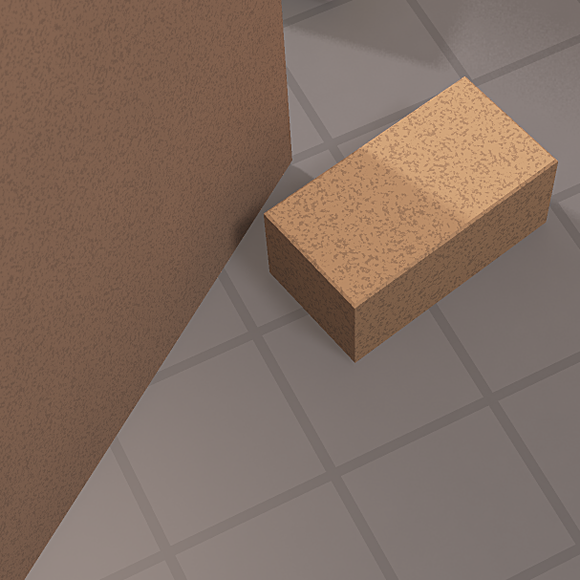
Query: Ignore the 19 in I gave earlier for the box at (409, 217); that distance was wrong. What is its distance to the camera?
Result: Approximately 17 in.
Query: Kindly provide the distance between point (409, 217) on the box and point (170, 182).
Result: Approximately 3 in.
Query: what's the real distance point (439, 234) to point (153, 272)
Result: Approximately 3.3 in.
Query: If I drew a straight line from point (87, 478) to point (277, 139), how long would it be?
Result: Approximately 4.7 in.
